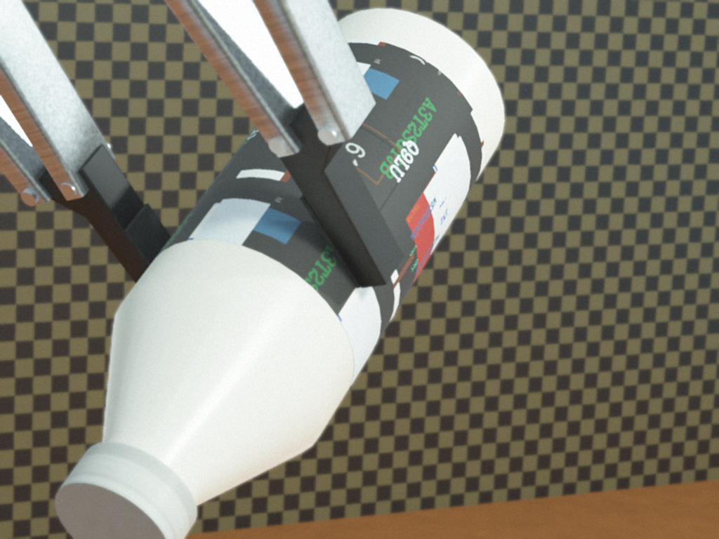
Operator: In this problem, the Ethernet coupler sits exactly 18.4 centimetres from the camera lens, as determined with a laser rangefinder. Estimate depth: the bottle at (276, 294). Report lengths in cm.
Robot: 44.1 centimetres
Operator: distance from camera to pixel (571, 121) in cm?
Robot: 364.1 centimetres
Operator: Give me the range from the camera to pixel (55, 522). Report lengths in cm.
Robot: 333.5 centimetres
